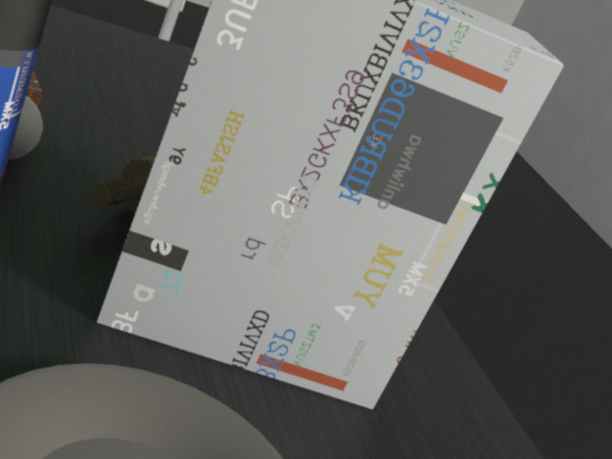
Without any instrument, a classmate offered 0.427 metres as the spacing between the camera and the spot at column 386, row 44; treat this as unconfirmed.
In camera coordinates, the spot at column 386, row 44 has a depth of 0.371 metres.
